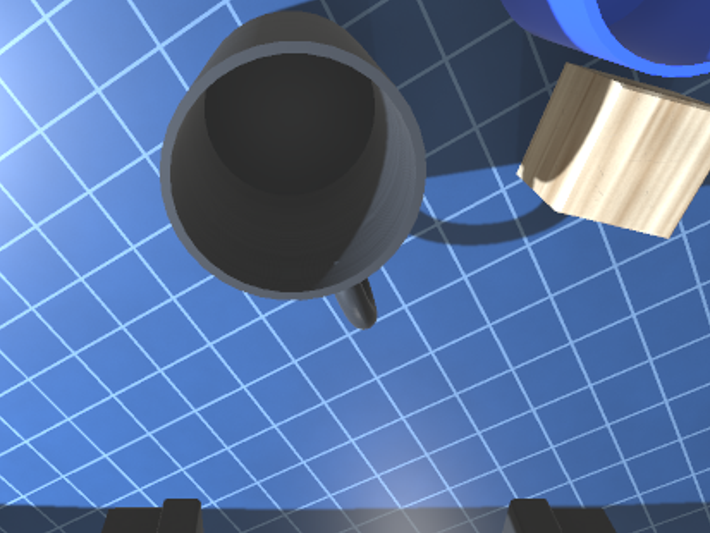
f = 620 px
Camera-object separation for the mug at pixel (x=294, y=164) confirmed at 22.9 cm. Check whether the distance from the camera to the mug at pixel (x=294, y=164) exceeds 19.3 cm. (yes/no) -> yes
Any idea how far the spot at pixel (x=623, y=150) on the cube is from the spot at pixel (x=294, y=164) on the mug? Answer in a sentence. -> From the spot at pixel (x=623, y=150) on the cube to the spot at pixel (x=294, y=164) on the mug it is 10.6 cm.
